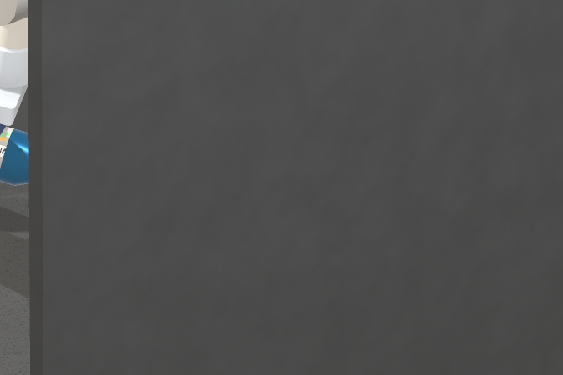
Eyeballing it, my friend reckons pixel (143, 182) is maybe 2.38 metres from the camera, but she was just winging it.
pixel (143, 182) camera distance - 2.66 metres
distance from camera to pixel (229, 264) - 2.77 metres
